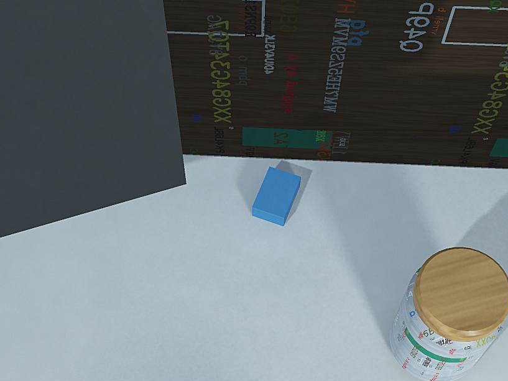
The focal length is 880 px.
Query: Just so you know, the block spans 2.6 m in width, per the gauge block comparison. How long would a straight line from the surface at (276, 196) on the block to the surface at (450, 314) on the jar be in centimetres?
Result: My estimate is 17.5 cm.
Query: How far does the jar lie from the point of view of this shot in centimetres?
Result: The depth is 50.6 cm.
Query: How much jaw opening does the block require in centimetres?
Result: About 2.6 cm, going by the photo. Is 2.6 m a typo?
